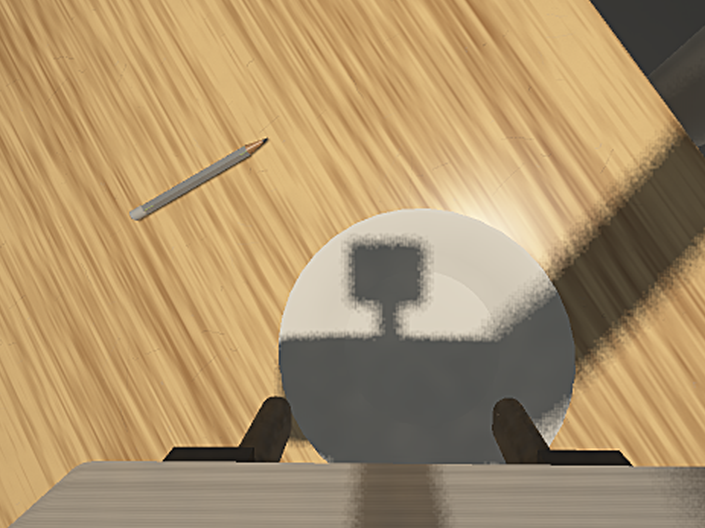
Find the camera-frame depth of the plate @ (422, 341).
254mm

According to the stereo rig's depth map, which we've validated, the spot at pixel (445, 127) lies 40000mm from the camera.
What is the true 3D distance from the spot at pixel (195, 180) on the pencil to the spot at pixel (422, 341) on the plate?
199mm

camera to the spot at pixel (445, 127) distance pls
That 40000mm doesn't fit this picture. I'd estimate 253mm.

